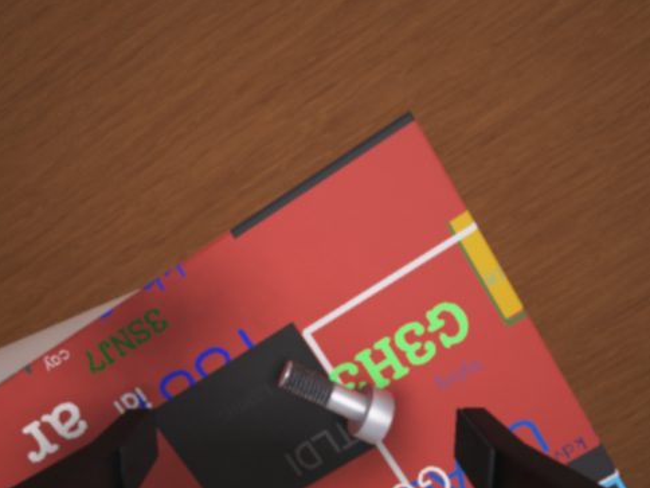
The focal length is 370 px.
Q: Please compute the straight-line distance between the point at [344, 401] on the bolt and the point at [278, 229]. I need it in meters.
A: approx. 0.078 m
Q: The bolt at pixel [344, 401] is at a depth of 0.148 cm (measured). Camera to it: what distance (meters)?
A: 0.148 cm can't be right. It looks like about 0.148 m.
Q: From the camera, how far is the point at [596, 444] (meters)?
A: approx. 0.176 m
